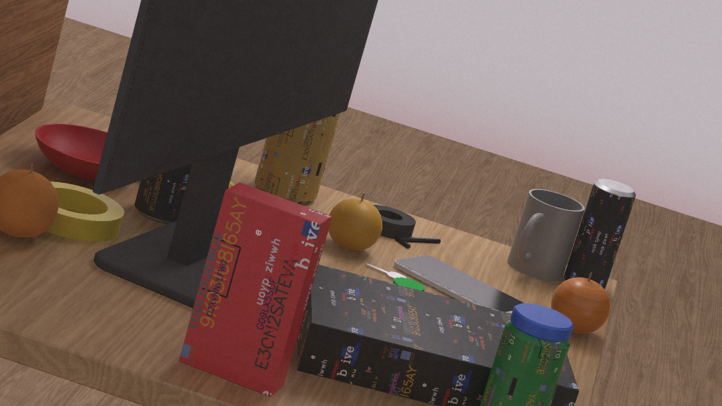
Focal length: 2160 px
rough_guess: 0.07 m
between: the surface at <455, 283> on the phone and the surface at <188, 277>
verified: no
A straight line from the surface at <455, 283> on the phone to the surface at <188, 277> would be 0.38 m long.
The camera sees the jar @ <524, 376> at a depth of 2.07 m.
